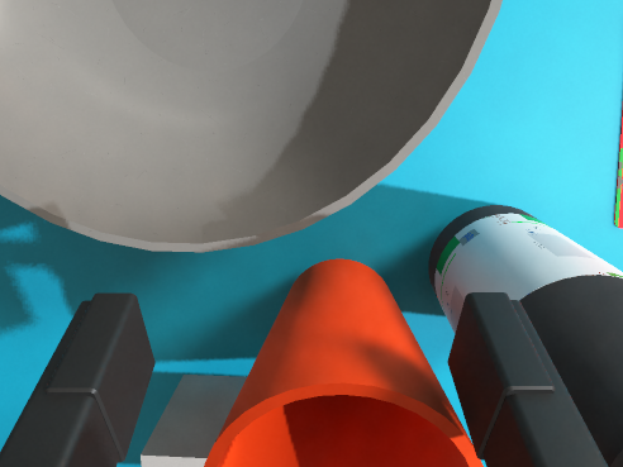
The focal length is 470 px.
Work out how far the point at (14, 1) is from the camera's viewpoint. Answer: ~17.2 cm
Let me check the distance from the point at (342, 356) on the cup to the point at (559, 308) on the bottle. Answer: ~5.4 cm
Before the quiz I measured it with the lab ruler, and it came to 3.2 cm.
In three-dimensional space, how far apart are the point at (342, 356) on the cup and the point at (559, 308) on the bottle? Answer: 3.2 cm
